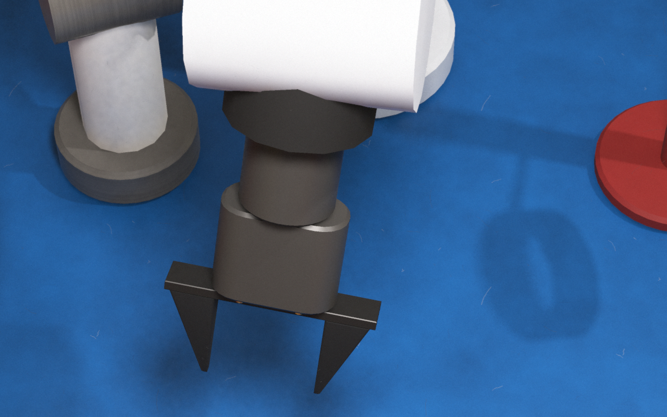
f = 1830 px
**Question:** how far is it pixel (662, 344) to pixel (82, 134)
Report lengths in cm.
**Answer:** 43.8 cm

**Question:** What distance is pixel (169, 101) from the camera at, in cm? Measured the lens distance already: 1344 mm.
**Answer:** 134.4 cm

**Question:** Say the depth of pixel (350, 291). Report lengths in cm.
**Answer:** 127.9 cm

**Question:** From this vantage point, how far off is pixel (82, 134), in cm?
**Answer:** 132.5 cm

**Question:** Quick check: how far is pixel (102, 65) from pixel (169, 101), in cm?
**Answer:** 10.9 cm

